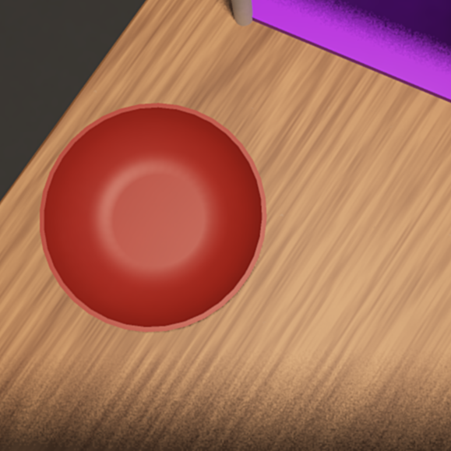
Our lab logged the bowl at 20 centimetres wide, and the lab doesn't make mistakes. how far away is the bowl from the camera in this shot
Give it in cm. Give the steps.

Actual span ≈ 20.0 cm (given)
Edge pixels: (71, 298), (233, 136)
Apparent span = √((233 - 71)² + (298 - 136)²) = 229 px
Focal length ≈ 940 px
Depth = focal length × actual span / apparent span = 940 × 20.0 / 229 = 82.1 cm
